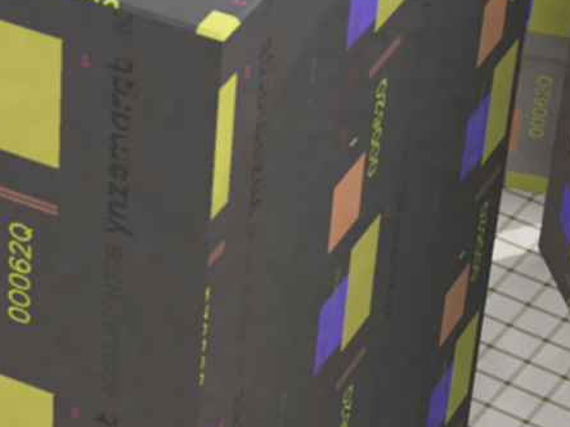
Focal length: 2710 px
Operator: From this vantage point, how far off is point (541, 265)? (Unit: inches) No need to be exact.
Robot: About 29 in
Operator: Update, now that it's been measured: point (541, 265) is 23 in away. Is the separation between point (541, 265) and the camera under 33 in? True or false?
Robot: True
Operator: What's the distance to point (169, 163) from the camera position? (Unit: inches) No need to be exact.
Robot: About 14 in
